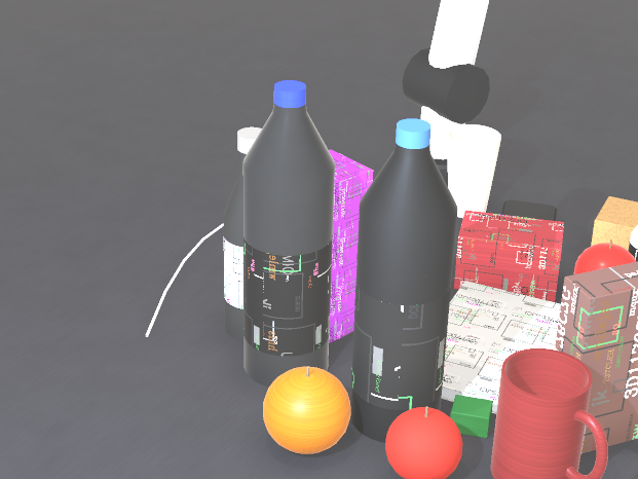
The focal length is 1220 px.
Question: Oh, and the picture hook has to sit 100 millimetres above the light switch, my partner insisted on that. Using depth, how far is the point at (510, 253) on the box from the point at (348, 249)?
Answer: 214 millimetres

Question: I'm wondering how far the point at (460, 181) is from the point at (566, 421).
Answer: 543 millimetres

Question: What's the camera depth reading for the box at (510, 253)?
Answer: 1385 millimetres

